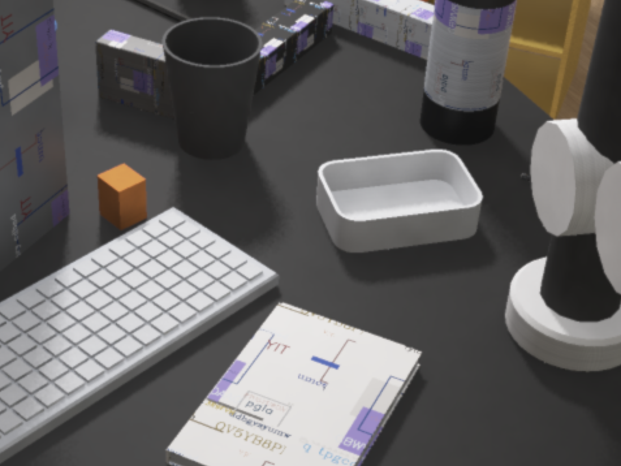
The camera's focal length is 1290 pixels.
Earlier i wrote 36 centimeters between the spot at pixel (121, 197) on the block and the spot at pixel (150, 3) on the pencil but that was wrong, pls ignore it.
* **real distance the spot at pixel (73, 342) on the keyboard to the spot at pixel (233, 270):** 15.4 centimeters
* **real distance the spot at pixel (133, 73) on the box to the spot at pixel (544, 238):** 43.1 centimeters
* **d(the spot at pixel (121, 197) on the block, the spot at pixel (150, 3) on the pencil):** 40.4 centimeters
